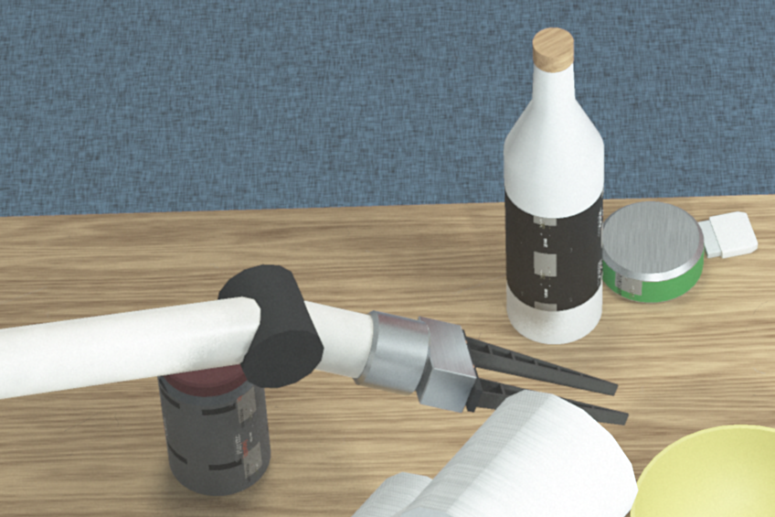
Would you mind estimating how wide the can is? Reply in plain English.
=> For the can, the width is 0.08 m.
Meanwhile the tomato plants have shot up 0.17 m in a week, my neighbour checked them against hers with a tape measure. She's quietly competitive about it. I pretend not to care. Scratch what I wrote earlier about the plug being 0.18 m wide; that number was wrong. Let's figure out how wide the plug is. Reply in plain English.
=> The physical width of the plug comes out to 0.04 m.
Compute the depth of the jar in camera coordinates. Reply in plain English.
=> The range from the camera to the jar is 2.74 m.
